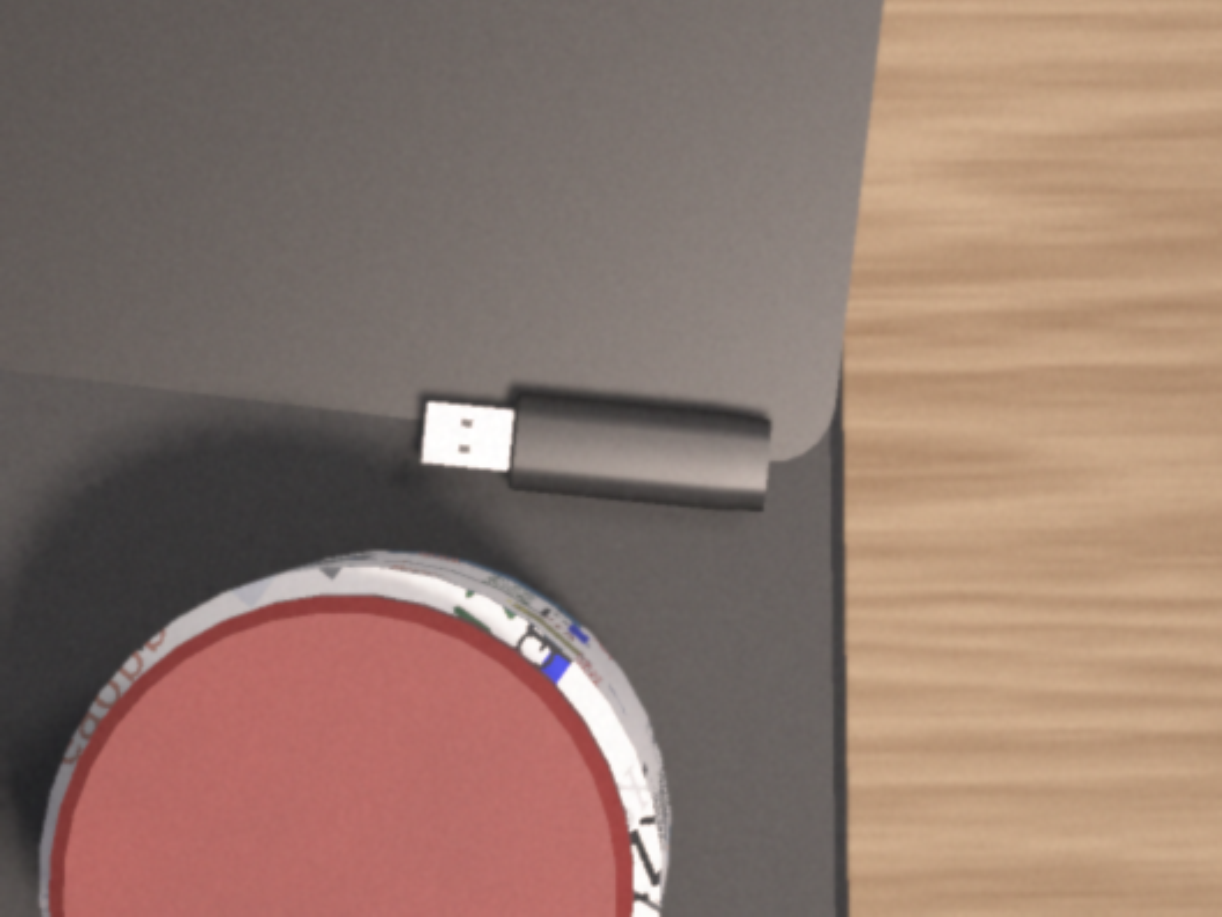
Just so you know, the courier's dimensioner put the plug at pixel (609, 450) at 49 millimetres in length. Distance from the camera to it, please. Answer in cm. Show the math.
Real size ~ 4.9 cm (your figure)
Endpoints: (423, 431), (767, 465)
Size in pixels = sqrt((767 - 423)**2 + (465 - 431)**2) = 346 px
Focal length ~ 6470 px
Depth = focal length * real size / size in pixels = 6470 * 4.9 / 346 = 91.6 cm
